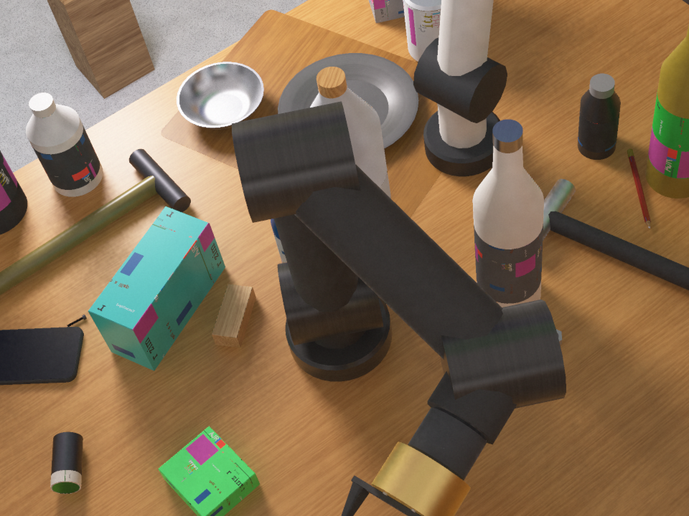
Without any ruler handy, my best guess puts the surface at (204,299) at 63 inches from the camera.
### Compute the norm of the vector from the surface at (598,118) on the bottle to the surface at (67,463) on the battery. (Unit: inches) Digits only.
29.5

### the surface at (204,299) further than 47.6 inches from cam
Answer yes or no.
yes

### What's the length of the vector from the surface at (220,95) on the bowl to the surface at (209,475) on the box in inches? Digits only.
23

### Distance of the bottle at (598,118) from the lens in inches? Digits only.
56

